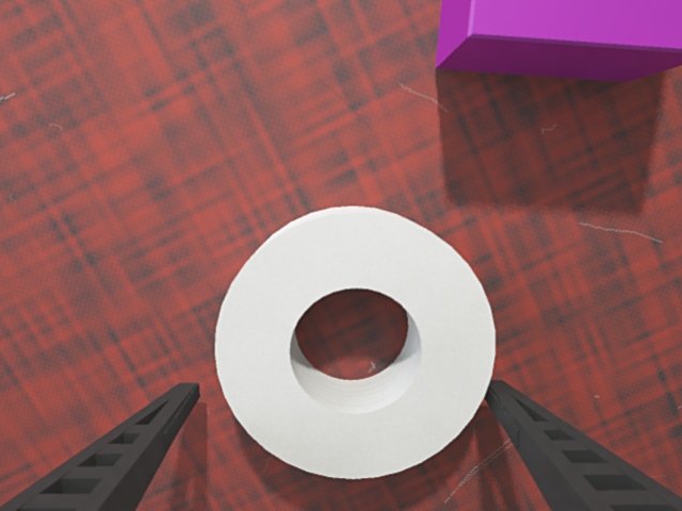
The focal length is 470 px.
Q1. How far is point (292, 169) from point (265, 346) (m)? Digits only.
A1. 0.046

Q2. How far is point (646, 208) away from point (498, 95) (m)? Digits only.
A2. 0.051

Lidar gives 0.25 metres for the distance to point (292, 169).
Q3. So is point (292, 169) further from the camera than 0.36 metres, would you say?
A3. no

